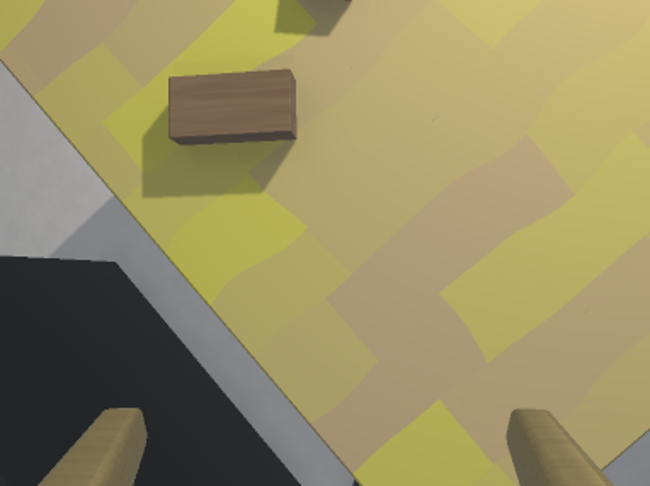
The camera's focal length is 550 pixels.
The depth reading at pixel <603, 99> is 0.34 m.
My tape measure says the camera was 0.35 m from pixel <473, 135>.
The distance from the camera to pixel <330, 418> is 0.35 m.
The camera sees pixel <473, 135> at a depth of 0.35 m.
